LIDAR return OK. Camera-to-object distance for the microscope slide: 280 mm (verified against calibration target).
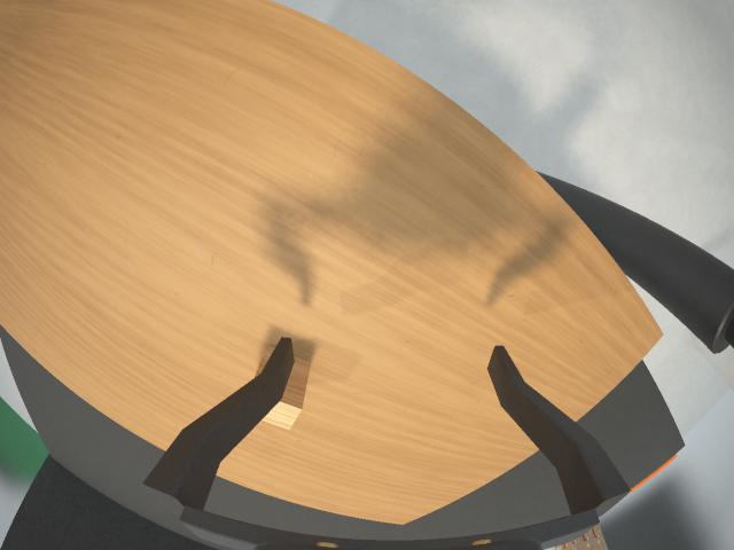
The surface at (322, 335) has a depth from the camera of 166 mm.
